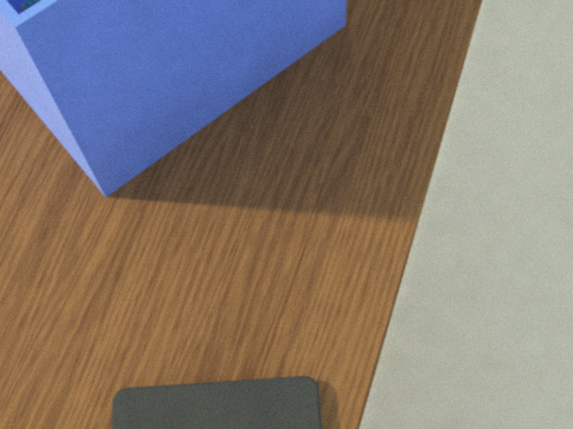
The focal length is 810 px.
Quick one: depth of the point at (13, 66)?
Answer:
23.8 inches
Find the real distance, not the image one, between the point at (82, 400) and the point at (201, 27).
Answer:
11.2 inches
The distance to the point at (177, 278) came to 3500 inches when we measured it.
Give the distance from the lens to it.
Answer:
I think there's been a mix-up: it looks like 24.6 inches, not 3500 inches.
